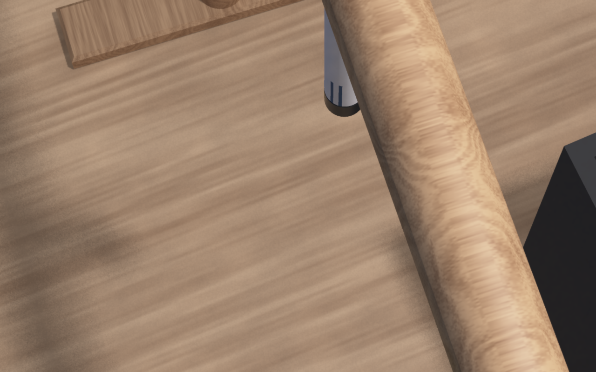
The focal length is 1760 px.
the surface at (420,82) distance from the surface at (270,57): 48.3 centimeters
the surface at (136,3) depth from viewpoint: 85.6 centimeters
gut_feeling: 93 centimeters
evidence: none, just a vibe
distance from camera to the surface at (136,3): 85.6 centimeters
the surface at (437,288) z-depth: 37.2 centimeters
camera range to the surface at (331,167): 84.2 centimeters
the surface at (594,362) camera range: 69.9 centimeters
